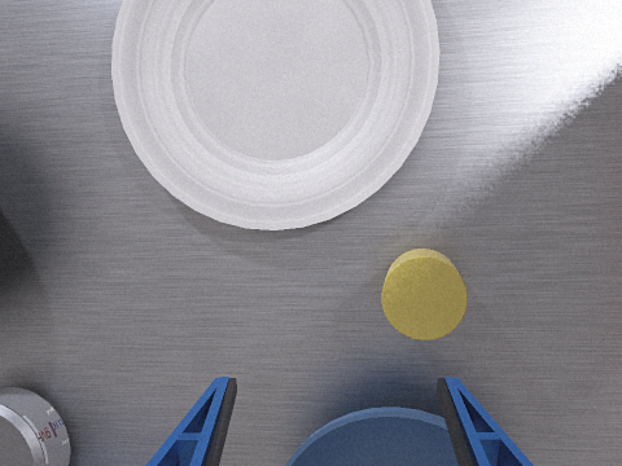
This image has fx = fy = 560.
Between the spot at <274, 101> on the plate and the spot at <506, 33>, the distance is 14.6 cm.
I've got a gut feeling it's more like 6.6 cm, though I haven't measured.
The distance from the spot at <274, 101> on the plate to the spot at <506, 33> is 14.6 cm.
